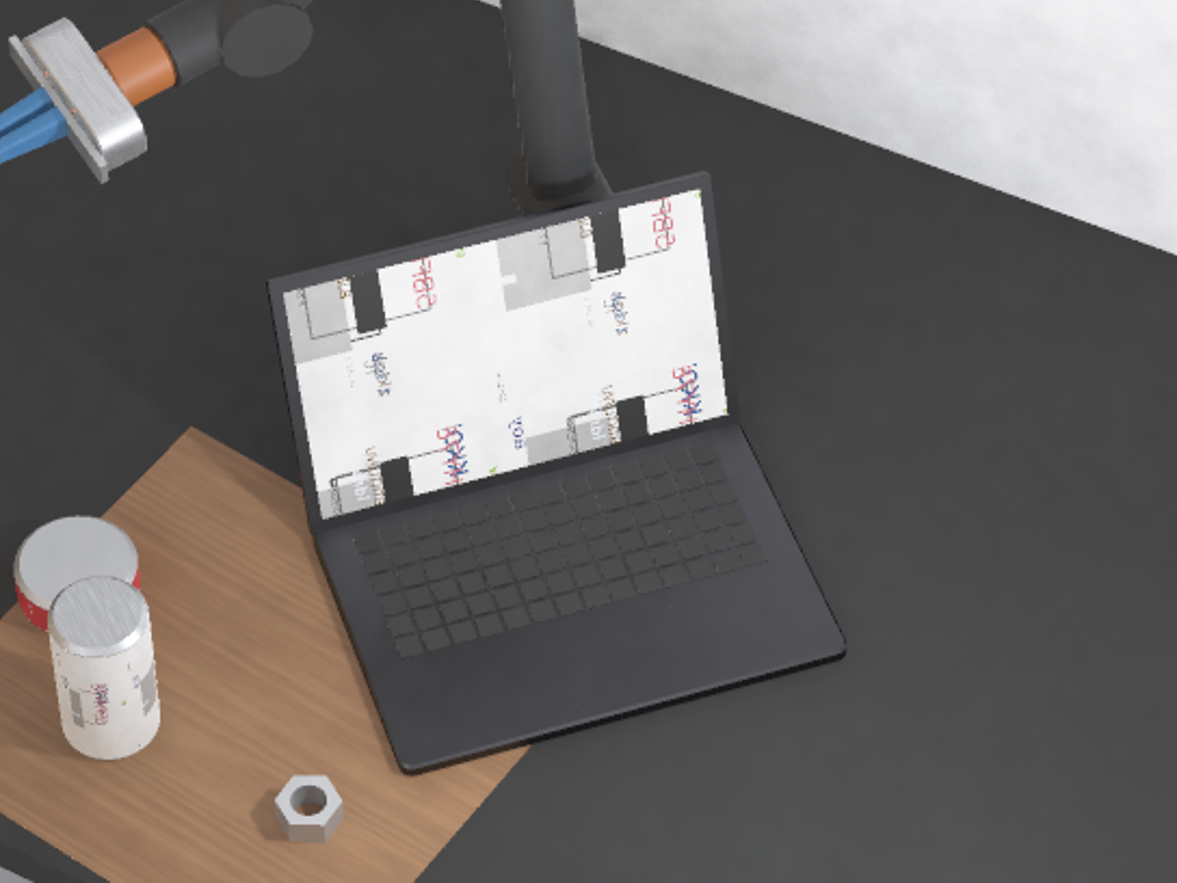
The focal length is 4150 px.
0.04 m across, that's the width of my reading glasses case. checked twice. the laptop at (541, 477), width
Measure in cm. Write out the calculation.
Distance ≈ 290.3 cm
Opposite edges: (313, 535), (739, 419)
Size in pixels = √((739 − 313)² + (535 − 419)²) = 442 px
Real size = distance × size in pixels / focal length = 290.3 × 442 / 4150 = 30.9 cm
